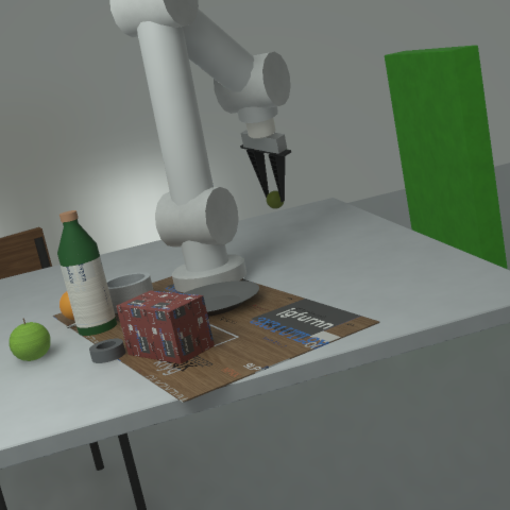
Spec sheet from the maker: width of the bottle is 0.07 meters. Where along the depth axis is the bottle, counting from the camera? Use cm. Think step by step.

Actual span = 7.0 cm (given)
Opposite edges: (64, 277), (102, 267)
Apparent span = sqrt((102 - 64)^2 + (277 - 267)^2) = 39 px
Focal length: about 860 px
Depth = focal length * actual span / apparent span = 860 * 7.0 / 39 = 154.4 cm
